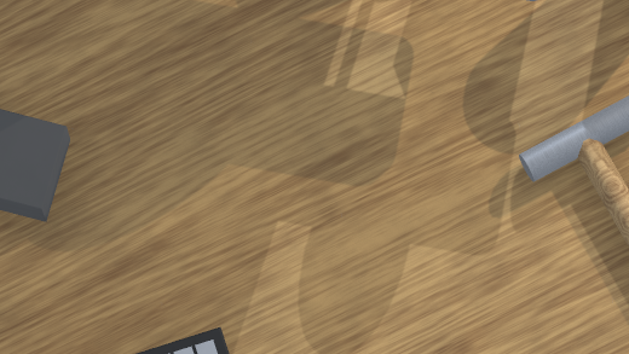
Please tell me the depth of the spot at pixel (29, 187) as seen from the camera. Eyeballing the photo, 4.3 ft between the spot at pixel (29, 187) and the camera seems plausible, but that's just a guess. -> 11 ft.
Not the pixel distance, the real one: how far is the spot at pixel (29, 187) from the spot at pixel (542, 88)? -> 1.5 ft.
